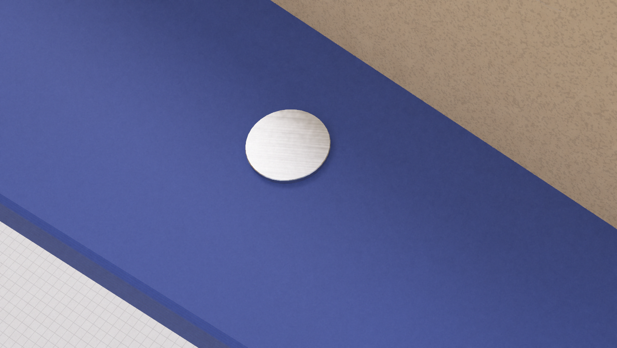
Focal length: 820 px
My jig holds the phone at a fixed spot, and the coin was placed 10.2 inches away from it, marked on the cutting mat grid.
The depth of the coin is 10.2 inches.
